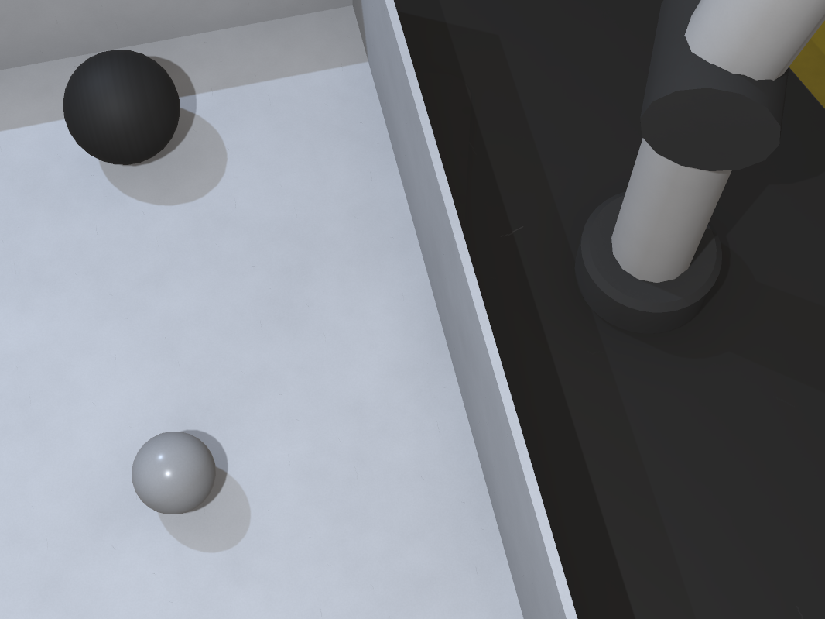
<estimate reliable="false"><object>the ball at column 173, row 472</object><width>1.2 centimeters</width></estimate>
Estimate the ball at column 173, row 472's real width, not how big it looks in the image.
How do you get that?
Distance ~ 63.8 cm
Edges: (131, 472), (215, 472)
Size in pixels = 215 - 131 = 84 px
Focal length ~ 1260 px
Actual size = distance * size in pixels / focal length = 63.8 * 84 / 1260 = 4.3 cm
